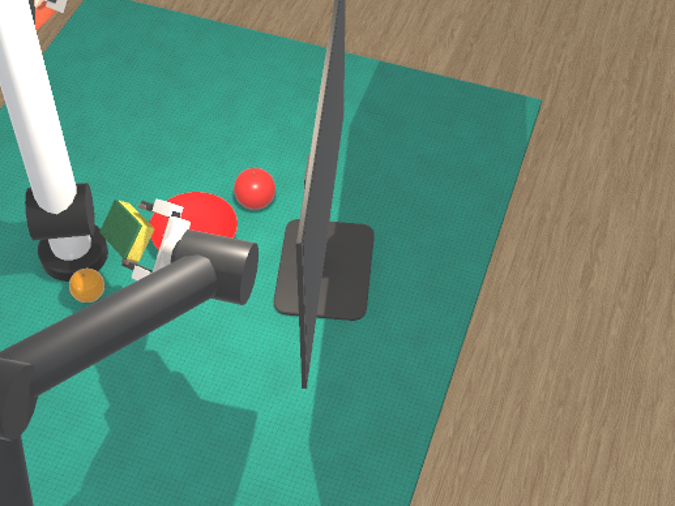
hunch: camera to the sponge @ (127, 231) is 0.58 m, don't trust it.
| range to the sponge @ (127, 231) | 1.76 m |
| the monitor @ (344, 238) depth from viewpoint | 1.99 m |
